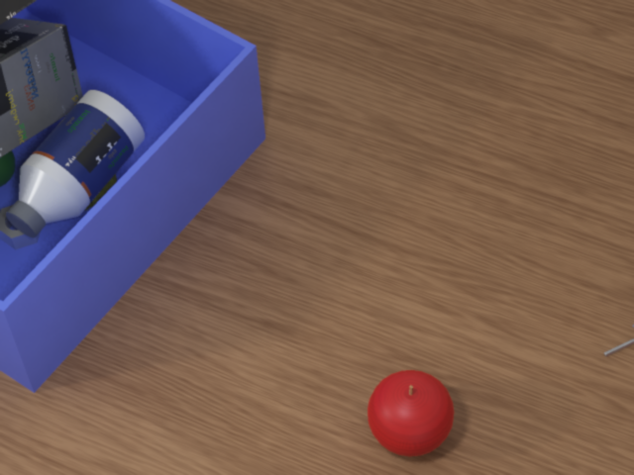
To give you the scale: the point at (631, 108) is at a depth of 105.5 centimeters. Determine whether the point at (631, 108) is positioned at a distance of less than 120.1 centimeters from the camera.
yes

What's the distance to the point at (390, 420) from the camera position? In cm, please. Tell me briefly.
Measured from the camera, the point at (390, 420) is 88.9 centimeters away.

